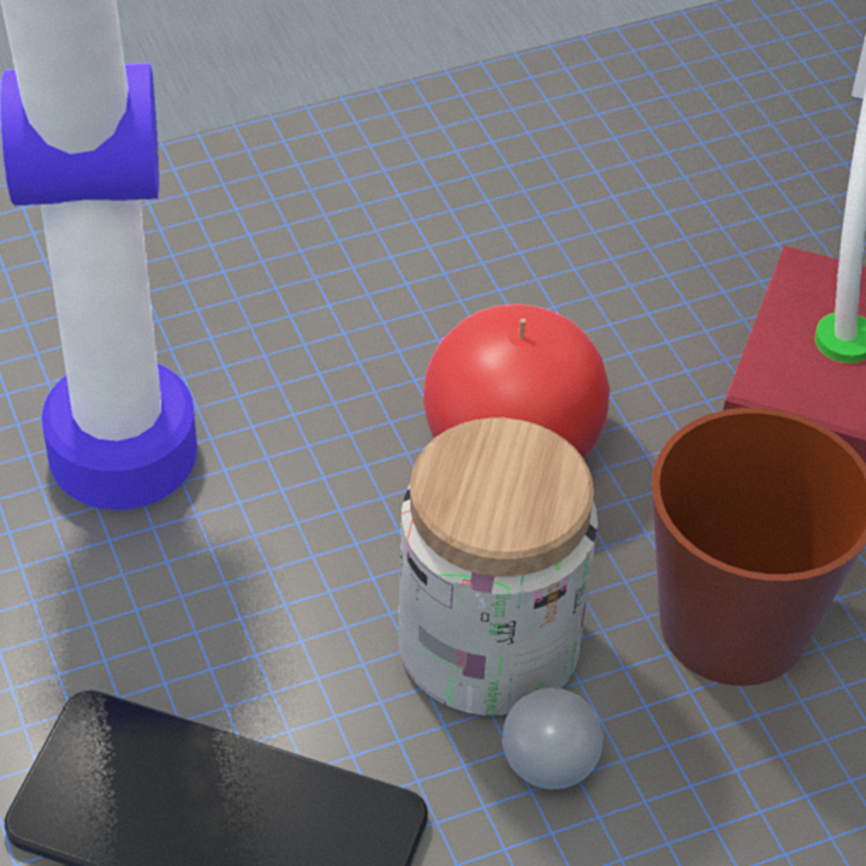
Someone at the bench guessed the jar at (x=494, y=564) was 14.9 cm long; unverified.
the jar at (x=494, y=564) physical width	7.3 cm
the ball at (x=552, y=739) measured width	3.8 cm
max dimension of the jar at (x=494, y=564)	12.4 cm
